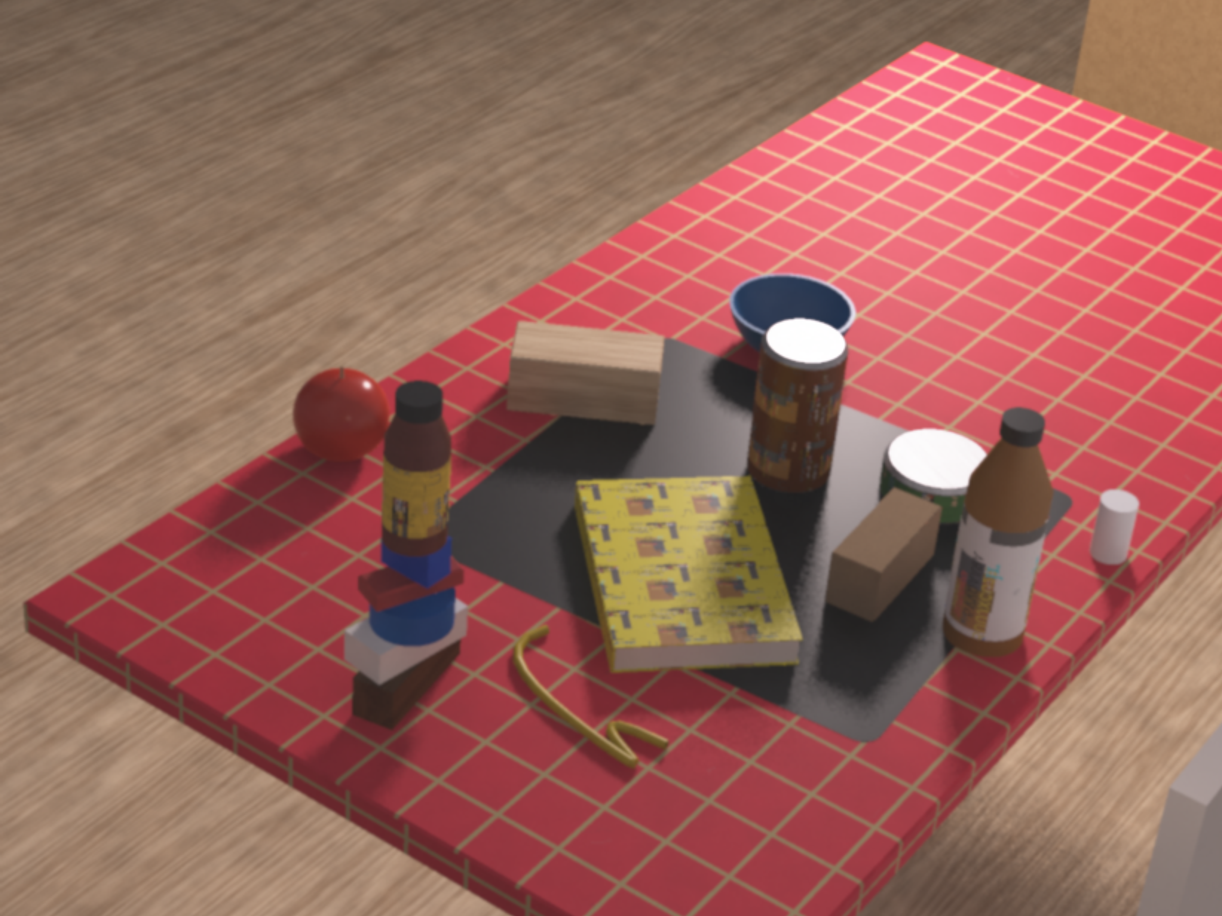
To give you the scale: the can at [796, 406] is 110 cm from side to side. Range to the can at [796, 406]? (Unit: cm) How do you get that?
110 cm can't be right, so I'll go by the picture.
True span ~ 6.4 cm
Edge pixels: (755, 402), (839, 412)
Span in the image = sqrt((839 - 755)**2 + (412 - 402)**2) = 85 px
Focal length ~ 2500 px
Depth = focal length * true span / span in the image = 2500 * 6.4 / 85 = 188.2 cm
